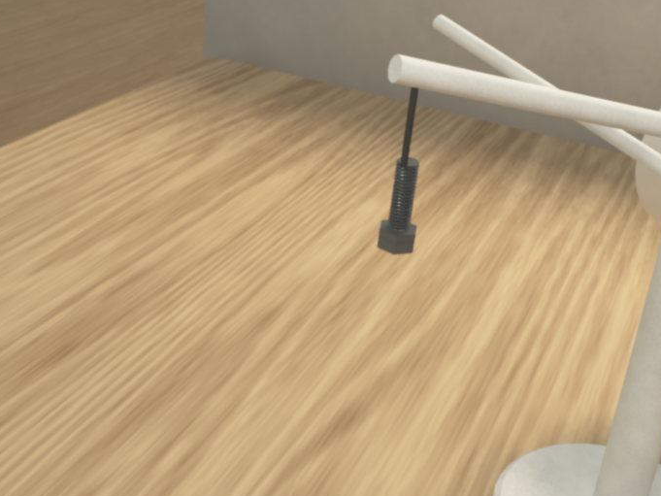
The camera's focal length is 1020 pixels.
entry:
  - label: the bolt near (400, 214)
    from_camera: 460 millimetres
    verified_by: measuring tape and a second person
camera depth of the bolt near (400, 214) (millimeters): 460
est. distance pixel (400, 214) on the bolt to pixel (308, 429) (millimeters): 279
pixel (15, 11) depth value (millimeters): 5718
